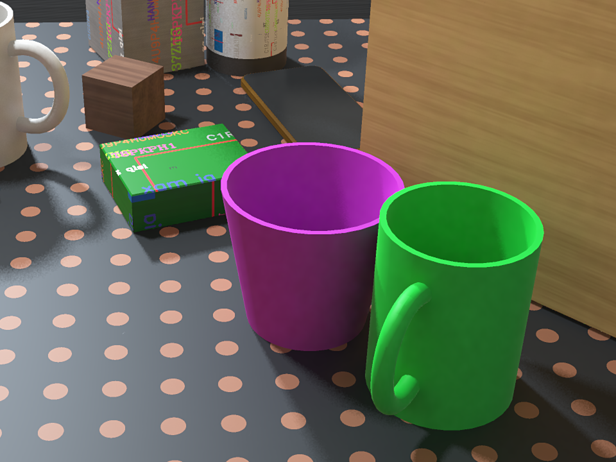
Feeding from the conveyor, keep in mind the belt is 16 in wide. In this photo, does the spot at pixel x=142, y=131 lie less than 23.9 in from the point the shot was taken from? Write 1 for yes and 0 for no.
0
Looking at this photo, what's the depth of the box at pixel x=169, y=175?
About 25.2 in.
